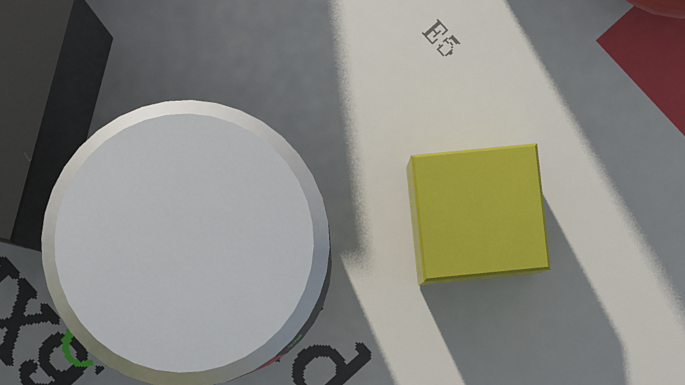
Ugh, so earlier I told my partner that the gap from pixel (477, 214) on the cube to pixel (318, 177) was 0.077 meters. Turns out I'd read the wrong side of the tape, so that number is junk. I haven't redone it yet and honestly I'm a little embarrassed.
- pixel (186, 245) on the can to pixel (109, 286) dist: 0.022 meters.
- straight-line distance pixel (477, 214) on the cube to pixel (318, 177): 0.063 meters.
